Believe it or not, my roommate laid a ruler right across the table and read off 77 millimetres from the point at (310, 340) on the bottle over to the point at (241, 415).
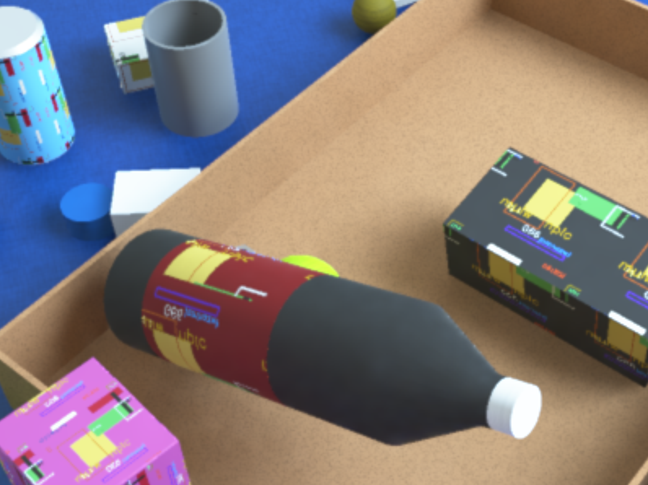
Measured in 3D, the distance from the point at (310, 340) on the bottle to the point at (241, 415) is 77 millimetres.
